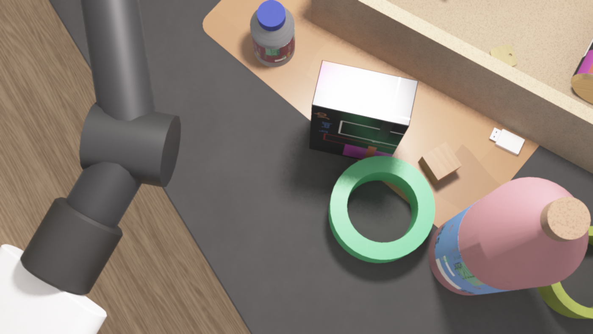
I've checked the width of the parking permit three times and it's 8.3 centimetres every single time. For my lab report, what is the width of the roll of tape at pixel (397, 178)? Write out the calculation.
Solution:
Distance from the camera ≈ 77.7 cm
Endpoints: (335, 237), (426, 180)
Apparent size = √((426 − 335)² + (237 − 180)²) = 107 px
Focal length ≈ 730 px
Real size = distance from the camera × apparent size ÷ focal length = 77.7 × 107 ÷ 730 = 11.4 cm
